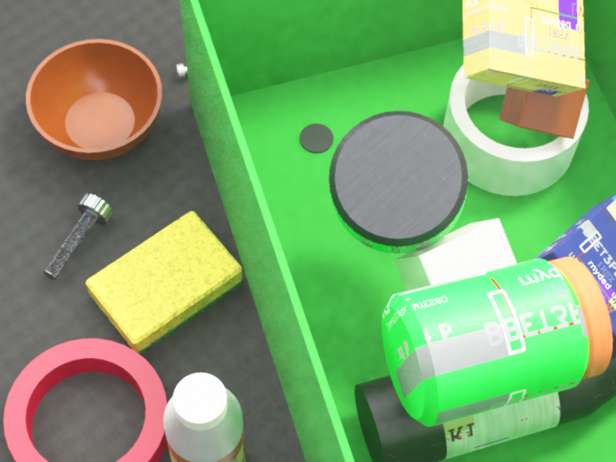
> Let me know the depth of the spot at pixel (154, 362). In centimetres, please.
87.7
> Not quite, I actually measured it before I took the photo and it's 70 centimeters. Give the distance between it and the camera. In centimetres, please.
70
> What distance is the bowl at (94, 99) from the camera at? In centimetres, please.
77.3
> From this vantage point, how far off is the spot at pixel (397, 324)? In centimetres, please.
59.6
